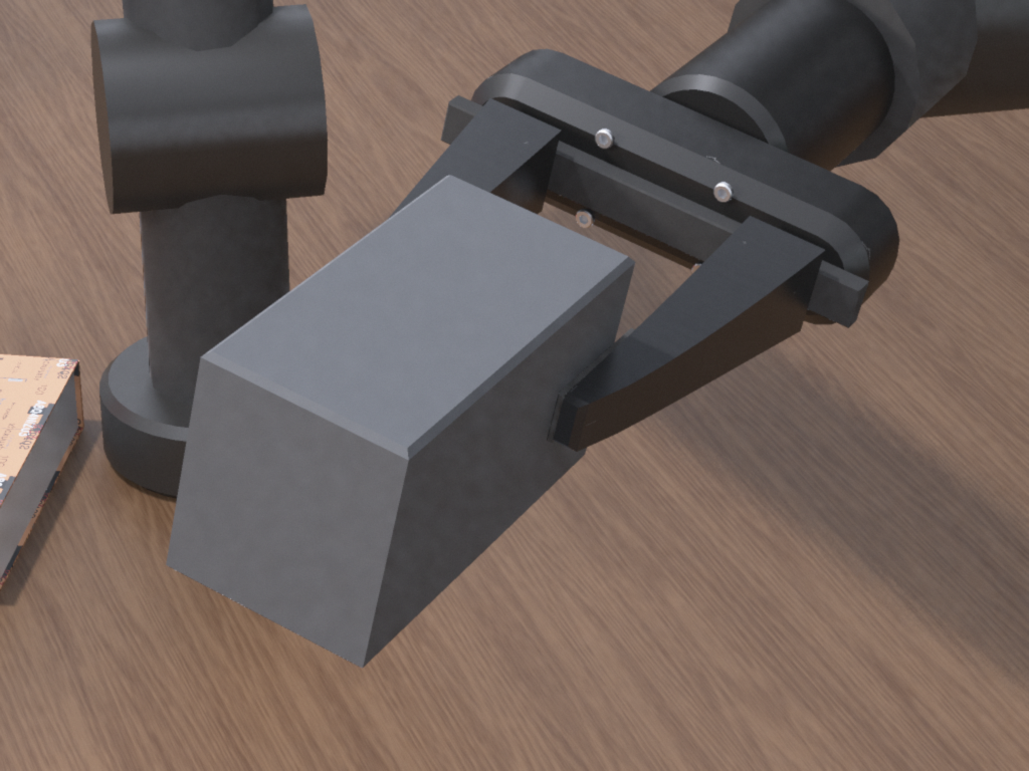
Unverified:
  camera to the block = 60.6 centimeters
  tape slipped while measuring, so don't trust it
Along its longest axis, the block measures 11.7 centimeters.
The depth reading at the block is 58.3 centimeters.
